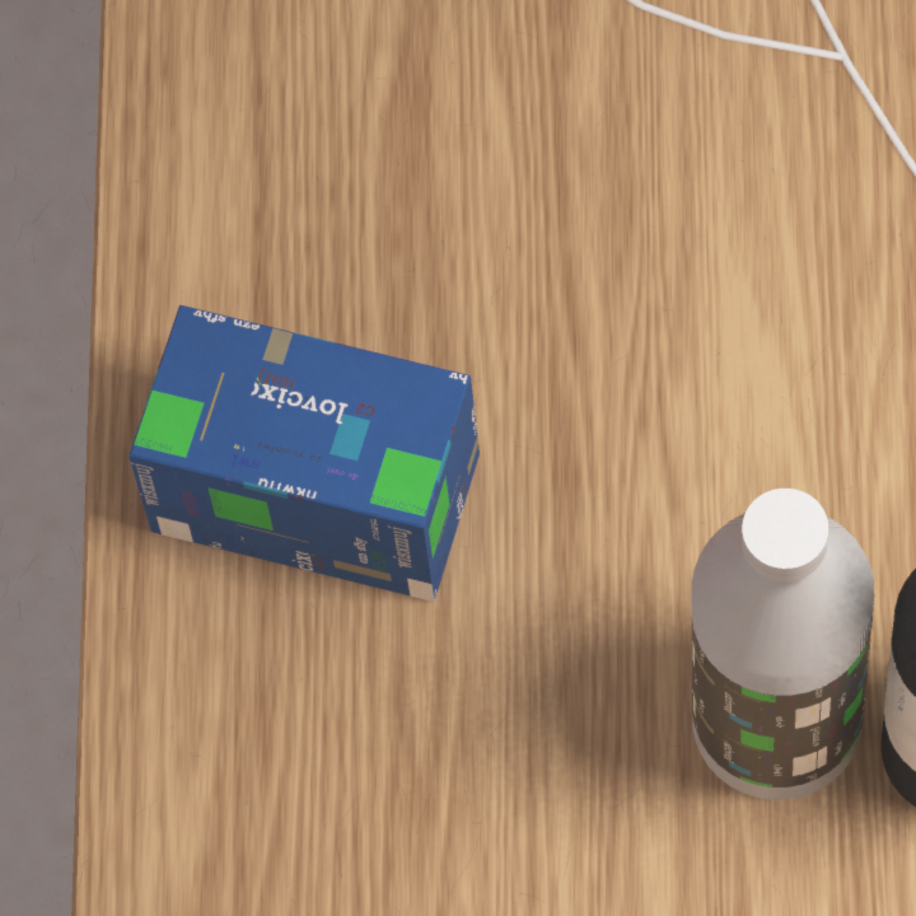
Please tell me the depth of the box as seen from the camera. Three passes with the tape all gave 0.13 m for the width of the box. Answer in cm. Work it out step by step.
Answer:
True size ≈ 13.0 cm, as given
Opposite edges: (144, 412), (467, 492)
Size in pixels = √((467 − 144)² + (492 − 412)²) = 333 px
Focal length ≈ 4760 px
Depth = focal length × true size / size in pixels = 4760 × 13.0 / 333 = 185.8 cm
